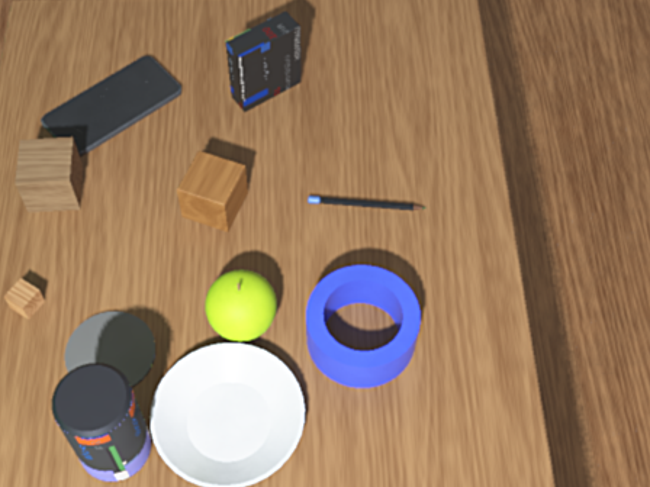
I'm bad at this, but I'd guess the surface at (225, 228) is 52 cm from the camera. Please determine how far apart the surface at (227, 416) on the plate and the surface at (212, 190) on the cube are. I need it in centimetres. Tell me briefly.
About 23 cm, straight-line.

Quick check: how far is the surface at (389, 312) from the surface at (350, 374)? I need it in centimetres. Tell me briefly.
9 cm

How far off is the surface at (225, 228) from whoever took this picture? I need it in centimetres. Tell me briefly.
Roughly 102.7 cm.

